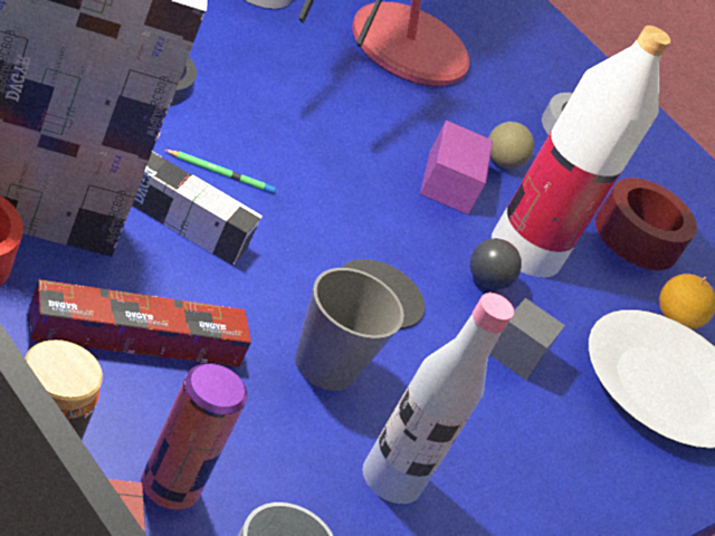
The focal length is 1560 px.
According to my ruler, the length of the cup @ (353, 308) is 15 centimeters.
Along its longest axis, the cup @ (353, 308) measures 15 centimeters.
